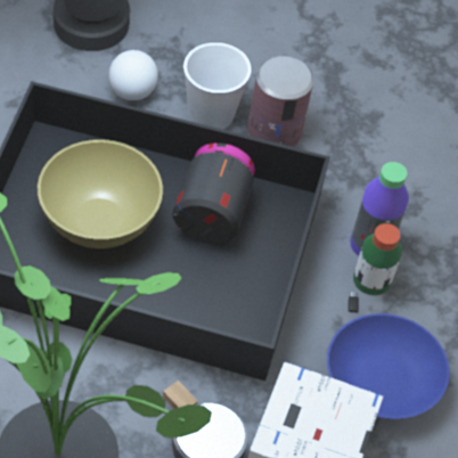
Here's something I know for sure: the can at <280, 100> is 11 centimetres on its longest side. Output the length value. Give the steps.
Real size = 11.0 cm (as stated)
There's nothing to calculate: the length is 11.0 cm.
